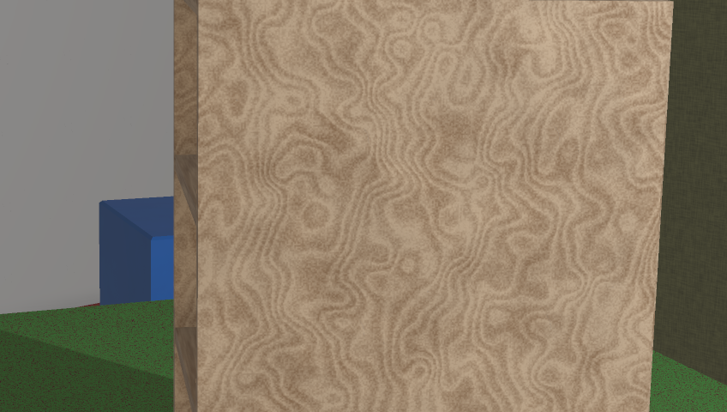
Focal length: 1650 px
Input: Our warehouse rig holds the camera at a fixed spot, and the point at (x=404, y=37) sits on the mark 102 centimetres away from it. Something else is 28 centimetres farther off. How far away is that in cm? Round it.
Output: 130 centimetres
